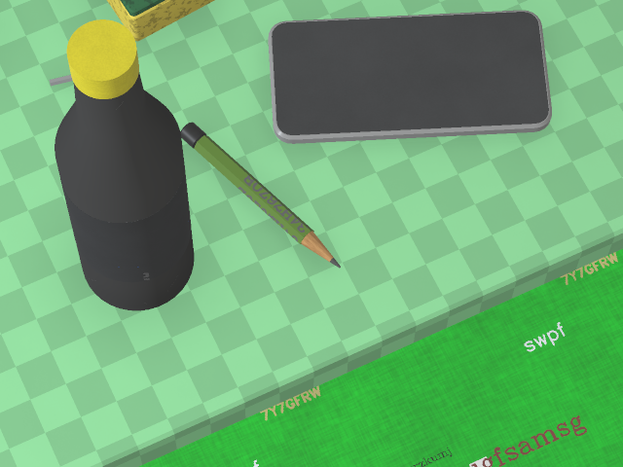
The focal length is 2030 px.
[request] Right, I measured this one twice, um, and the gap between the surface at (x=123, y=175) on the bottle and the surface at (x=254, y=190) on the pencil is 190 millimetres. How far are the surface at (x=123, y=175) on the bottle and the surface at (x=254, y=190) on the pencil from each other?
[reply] 190 millimetres
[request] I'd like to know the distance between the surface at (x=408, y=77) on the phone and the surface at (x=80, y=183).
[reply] 282 millimetres
